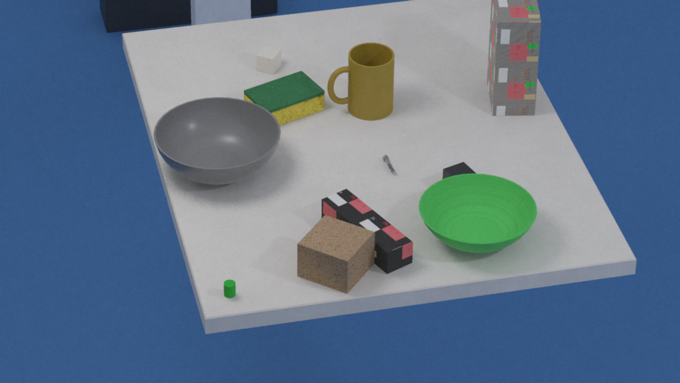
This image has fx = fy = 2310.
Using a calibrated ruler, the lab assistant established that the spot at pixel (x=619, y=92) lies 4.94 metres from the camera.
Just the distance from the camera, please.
4.94 metres
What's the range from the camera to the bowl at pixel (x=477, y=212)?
3.41 metres
